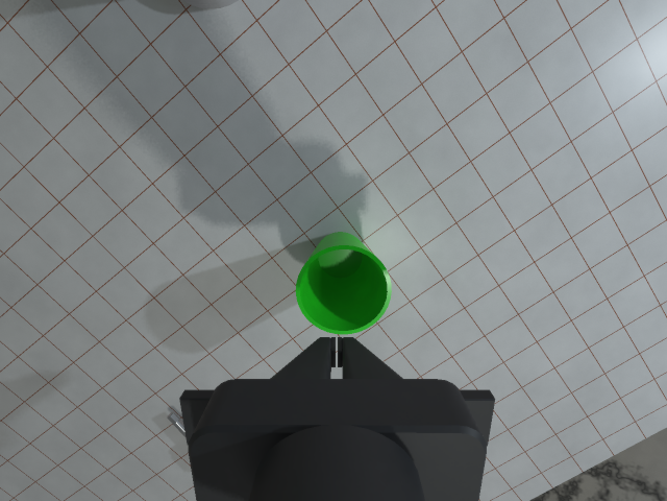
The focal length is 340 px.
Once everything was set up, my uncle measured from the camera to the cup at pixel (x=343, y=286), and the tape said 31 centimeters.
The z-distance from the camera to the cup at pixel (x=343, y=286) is 31 centimeters.
